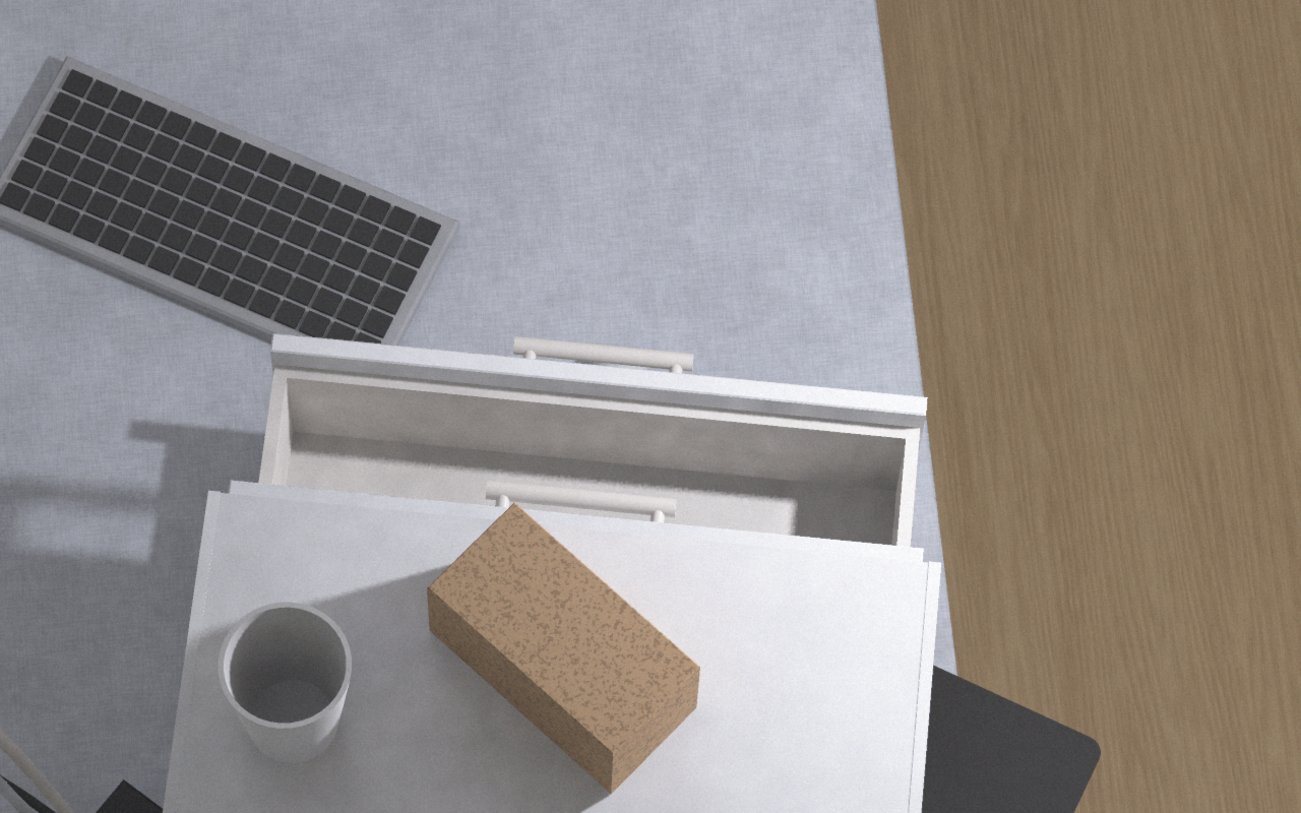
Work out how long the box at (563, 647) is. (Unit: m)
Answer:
It comes to about 0.15 m.
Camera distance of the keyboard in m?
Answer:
I'd estimate 3.34 m.
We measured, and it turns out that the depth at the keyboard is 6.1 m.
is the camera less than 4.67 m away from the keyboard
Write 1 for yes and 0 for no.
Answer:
0
